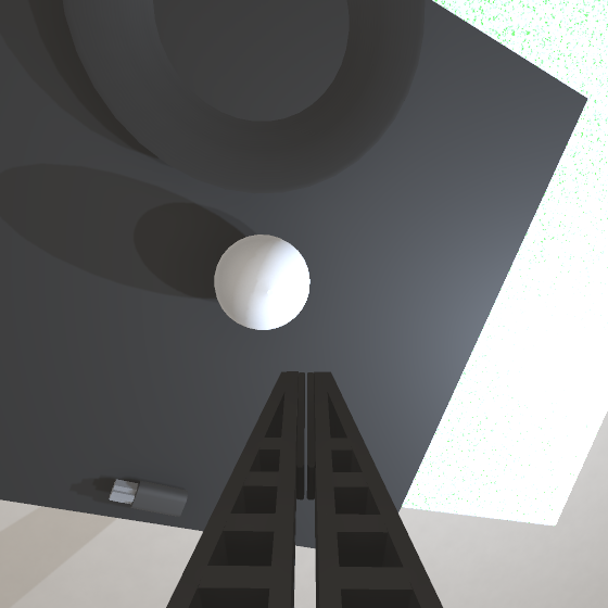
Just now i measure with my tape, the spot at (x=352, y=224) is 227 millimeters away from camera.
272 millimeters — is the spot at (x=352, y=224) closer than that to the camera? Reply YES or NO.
YES.

